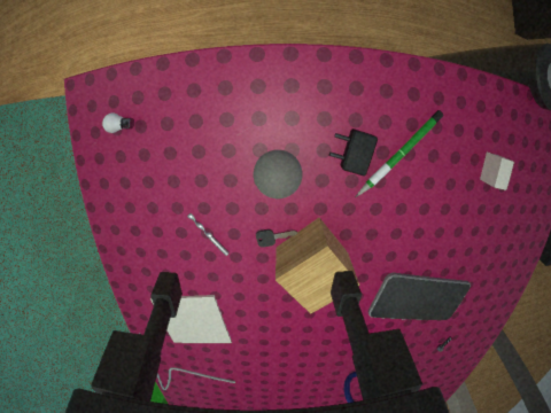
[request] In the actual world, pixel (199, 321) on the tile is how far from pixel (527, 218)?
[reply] About 51.6 centimetres.
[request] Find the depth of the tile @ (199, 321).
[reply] About 35.7 centimetres.
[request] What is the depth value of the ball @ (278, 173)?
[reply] About 22.8 centimetres.
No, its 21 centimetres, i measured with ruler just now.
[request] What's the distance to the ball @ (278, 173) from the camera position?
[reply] 21 centimetres.
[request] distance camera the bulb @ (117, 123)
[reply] About 21.7 centimetres.
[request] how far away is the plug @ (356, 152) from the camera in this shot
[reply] About 22.8 centimetres.
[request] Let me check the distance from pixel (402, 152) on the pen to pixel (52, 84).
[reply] About 139 centimetres.
